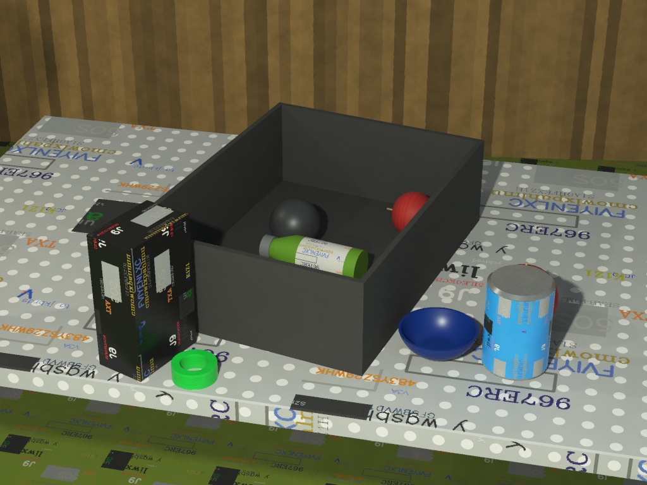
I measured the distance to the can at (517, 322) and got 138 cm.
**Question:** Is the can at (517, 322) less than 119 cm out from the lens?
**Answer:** no

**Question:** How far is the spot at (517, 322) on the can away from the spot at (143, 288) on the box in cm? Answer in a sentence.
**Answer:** The spot at (517, 322) on the can and the spot at (143, 288) on the box are 40 cm apart.

